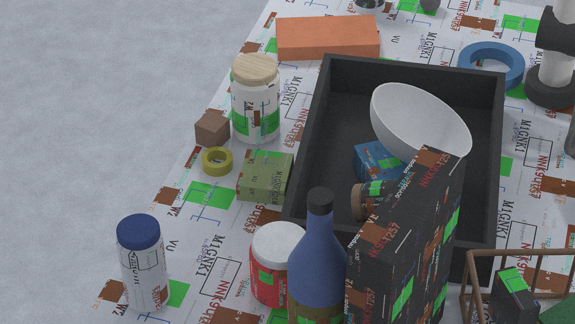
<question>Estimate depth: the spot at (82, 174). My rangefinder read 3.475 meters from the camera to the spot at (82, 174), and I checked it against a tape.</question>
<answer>3.475 meters</answer>
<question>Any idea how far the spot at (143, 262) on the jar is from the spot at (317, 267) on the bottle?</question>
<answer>Approx. 0.347 meters</answer>
